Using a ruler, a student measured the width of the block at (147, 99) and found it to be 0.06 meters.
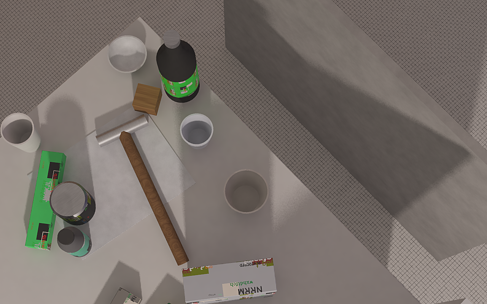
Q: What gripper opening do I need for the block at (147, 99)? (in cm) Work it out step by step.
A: Real size = 6.0 cm (as stated)
No estimate is needed, so the answer is 6.0 cm.
